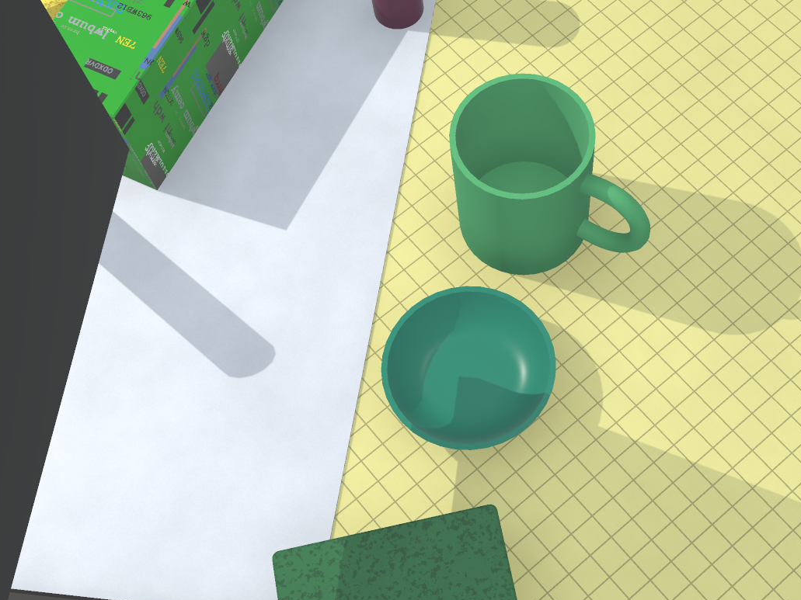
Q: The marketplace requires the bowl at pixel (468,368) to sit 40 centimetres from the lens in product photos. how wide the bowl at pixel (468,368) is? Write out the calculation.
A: Depth ≈ 59.6 cm
Opposite edges: (391, 406), (545, 329)
Size in the image = √((545 − 391)² + (406 − 329)²) = 172 px
Focal length ≈ 1200 px
Actual size = depth × size in the image ÷ focal length = 59.6 × 172 ÷ 1200 = 8.5 cm
